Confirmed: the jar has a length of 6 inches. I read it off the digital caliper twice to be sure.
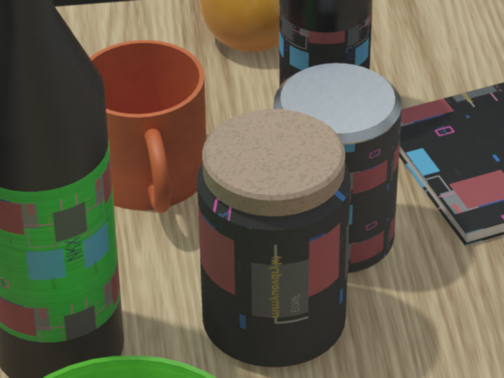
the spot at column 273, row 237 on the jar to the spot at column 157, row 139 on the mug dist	6 inches
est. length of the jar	6 inches
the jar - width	3 inches
